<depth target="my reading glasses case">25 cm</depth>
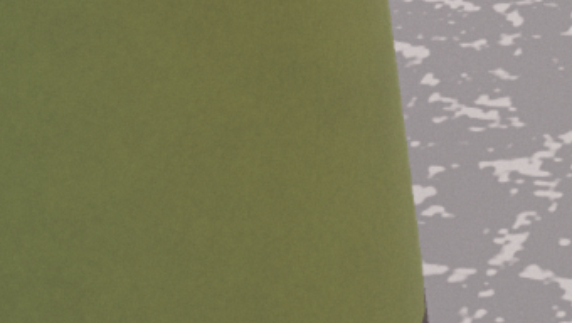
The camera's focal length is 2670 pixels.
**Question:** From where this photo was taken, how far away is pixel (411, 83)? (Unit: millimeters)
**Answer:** 372 mm

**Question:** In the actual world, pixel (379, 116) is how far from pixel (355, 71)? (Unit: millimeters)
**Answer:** 8 mm

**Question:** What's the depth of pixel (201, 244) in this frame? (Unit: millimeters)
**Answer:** 219 mm

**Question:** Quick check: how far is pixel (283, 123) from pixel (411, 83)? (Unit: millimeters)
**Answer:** 151 mm

